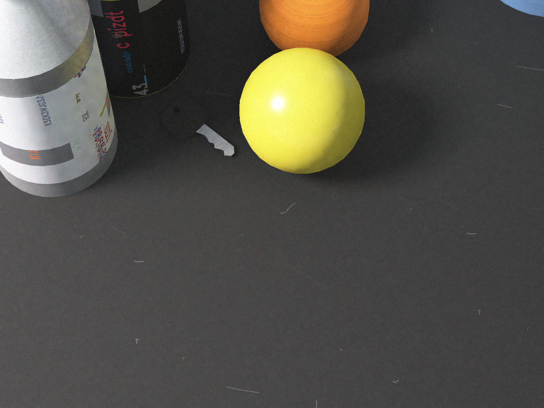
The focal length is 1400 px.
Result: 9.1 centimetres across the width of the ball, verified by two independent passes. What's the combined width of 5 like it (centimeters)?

That would be 45.5cm.

